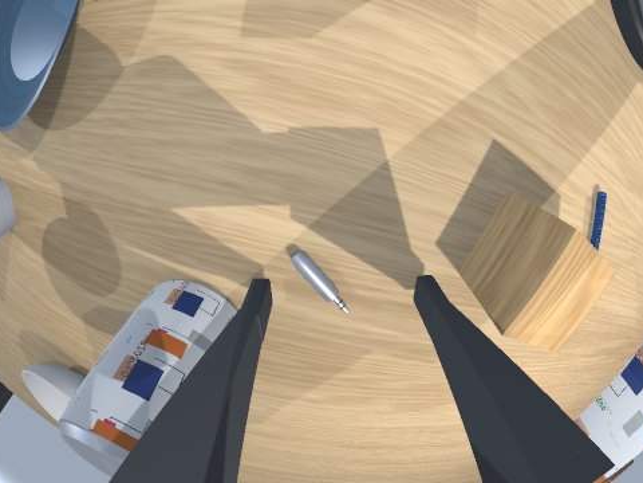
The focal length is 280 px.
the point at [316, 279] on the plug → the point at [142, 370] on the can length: 93 mm
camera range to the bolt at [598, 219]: 122 mm
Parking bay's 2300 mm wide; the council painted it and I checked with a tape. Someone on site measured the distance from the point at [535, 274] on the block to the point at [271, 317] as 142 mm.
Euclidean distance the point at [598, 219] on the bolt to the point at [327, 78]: 190 mm
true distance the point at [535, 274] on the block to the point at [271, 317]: 142 mm
